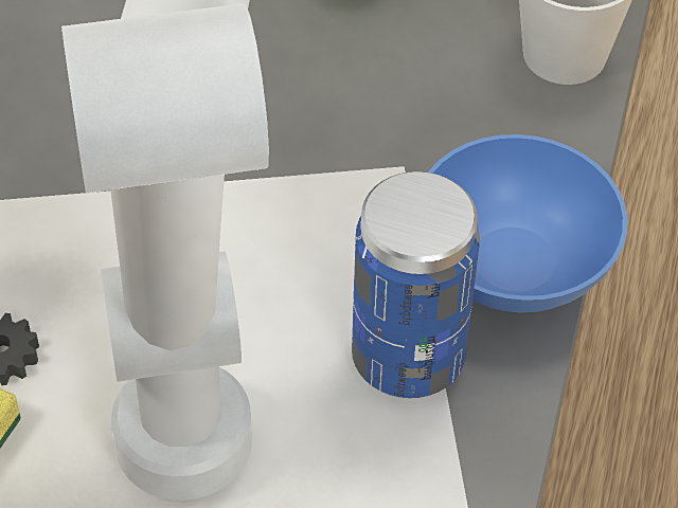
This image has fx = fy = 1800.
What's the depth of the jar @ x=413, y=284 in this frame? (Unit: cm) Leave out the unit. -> 99.3
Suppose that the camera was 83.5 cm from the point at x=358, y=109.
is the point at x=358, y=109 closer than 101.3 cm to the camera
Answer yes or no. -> Yes
